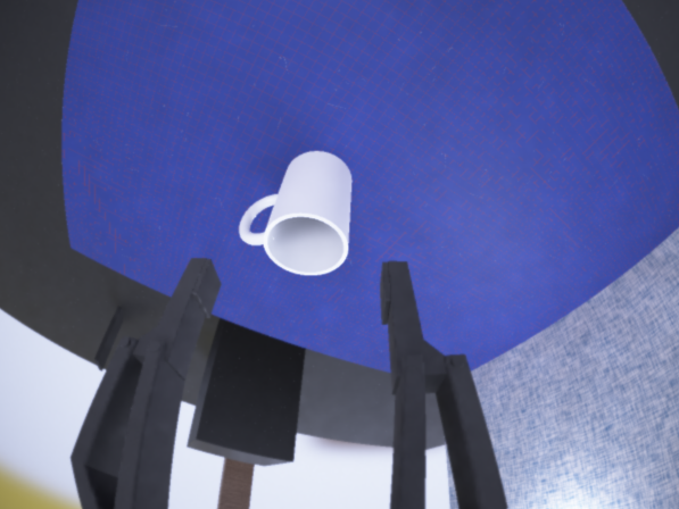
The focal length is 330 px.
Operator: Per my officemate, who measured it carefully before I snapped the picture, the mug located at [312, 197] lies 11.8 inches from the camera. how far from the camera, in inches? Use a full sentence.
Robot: The camera is separated from the mug located at [312, 197] by 11.8 inches.
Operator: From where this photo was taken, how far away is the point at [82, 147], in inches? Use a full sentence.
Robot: Along the camera's viewing axis, the point at [82, 147] is 14.1 inches out.
